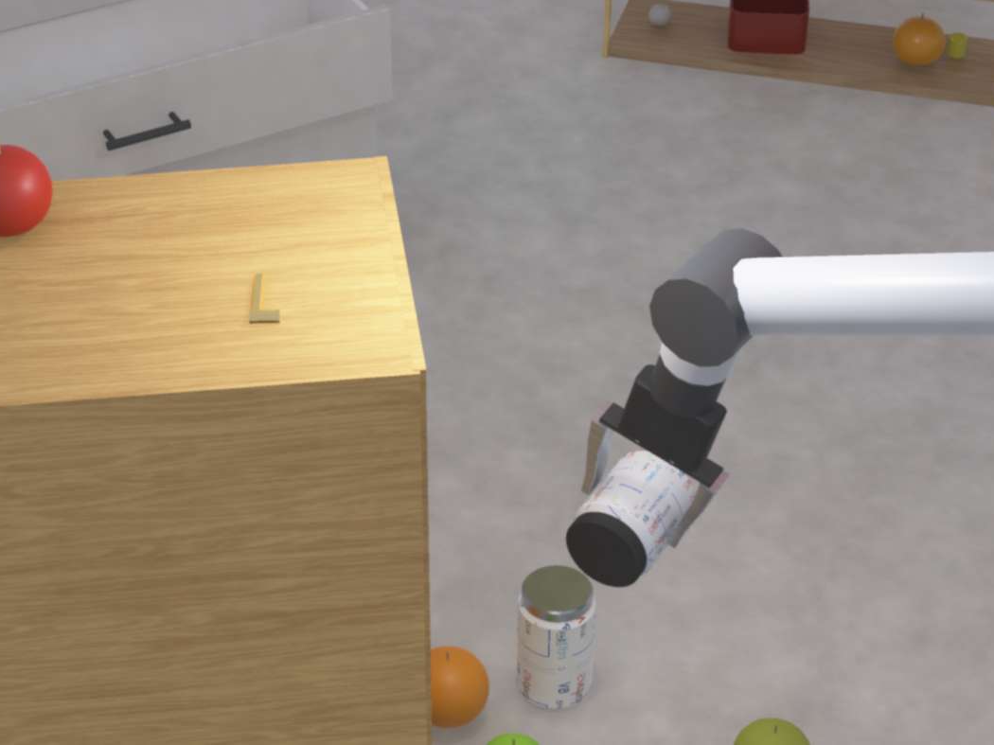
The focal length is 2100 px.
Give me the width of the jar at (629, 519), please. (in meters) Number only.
0.08

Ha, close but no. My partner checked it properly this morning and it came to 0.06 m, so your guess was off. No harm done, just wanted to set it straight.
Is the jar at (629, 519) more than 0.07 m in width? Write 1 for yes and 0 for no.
0

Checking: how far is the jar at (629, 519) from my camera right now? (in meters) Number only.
1.37

